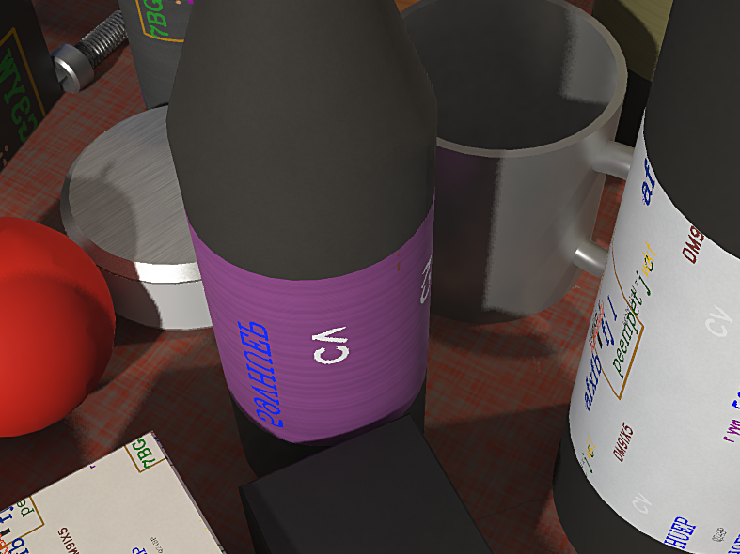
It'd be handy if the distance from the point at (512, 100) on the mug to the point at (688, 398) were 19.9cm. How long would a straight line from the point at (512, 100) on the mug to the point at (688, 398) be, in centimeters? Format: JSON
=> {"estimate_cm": 18.4}
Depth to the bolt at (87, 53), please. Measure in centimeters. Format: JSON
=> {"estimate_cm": 43.7}
